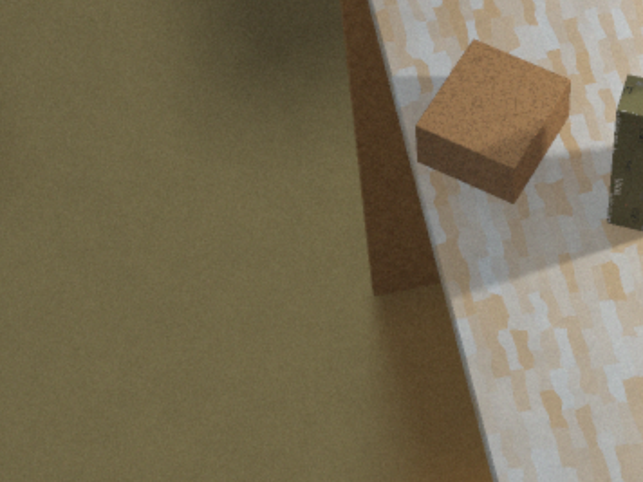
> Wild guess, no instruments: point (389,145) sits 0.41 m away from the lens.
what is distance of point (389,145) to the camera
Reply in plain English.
Approximately 2.62 m.
